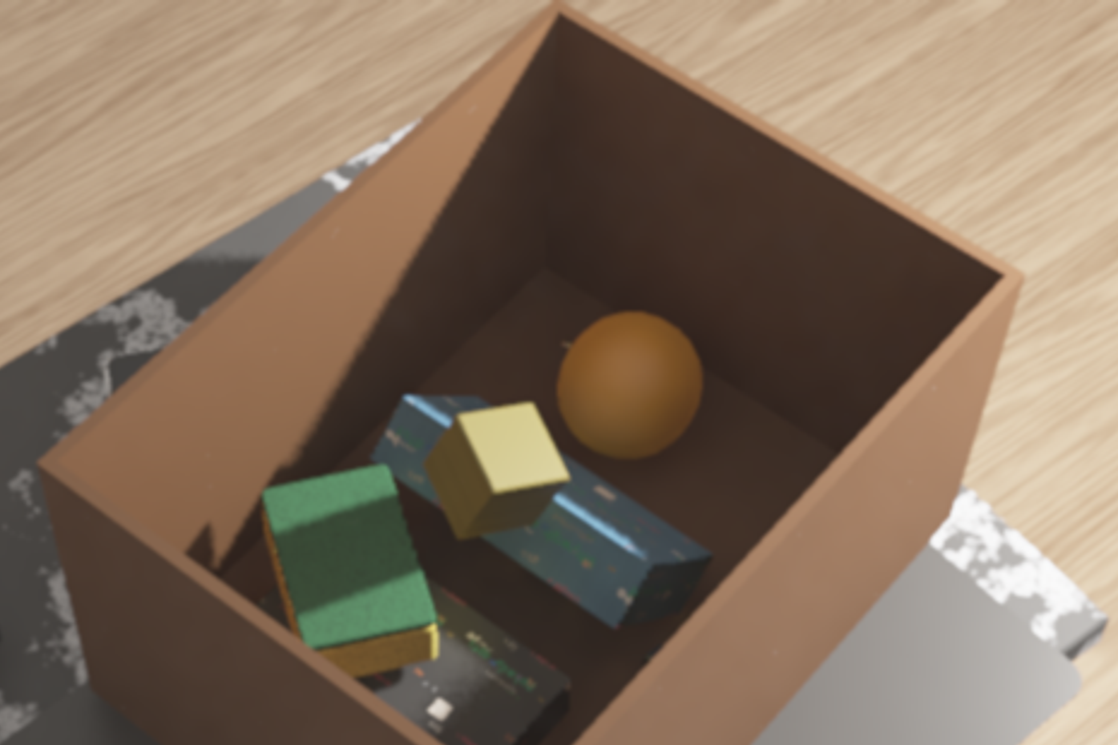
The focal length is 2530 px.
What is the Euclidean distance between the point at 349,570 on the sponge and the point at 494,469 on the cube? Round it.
About 10cm apart.
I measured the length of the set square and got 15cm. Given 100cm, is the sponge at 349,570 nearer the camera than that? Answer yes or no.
No.
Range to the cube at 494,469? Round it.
I'd say 130cm.
